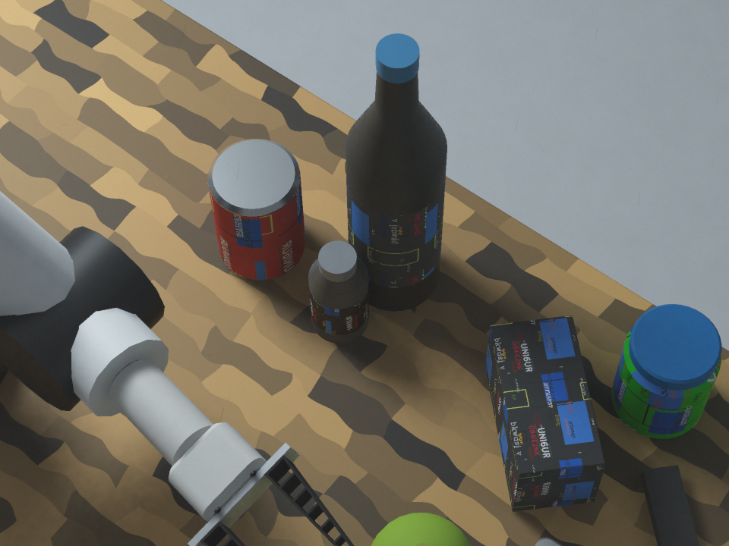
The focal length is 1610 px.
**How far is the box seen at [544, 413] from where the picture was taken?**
Roughly 1.211 m

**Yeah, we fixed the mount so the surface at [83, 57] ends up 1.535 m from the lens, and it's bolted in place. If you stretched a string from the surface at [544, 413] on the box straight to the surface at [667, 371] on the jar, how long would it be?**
Roughly 0.1 m

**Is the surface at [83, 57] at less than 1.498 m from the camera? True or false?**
False

